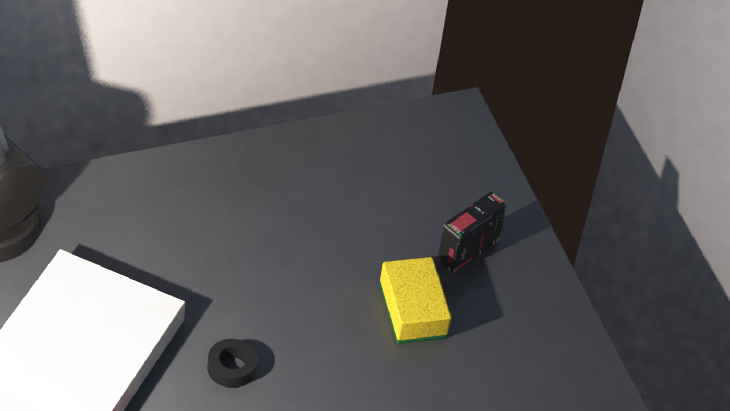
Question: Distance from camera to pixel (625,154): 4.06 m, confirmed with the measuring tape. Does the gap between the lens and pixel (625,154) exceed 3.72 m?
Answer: yes

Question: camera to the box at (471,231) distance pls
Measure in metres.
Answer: 3.53

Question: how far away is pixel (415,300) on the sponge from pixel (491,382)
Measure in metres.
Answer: 0.17

